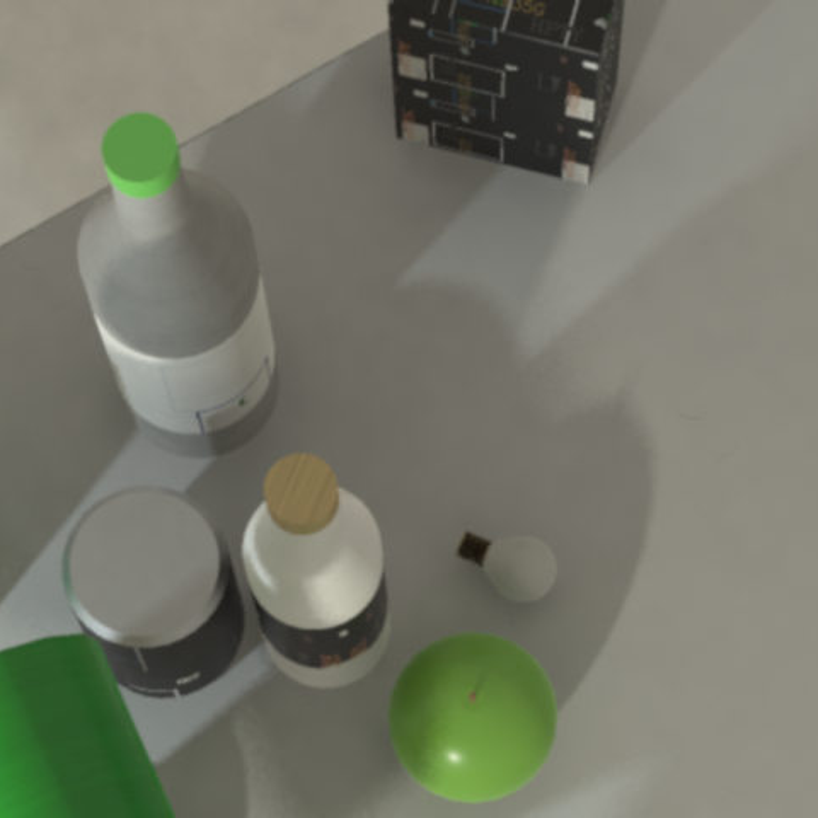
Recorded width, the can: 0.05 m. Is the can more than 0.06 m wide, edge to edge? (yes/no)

no

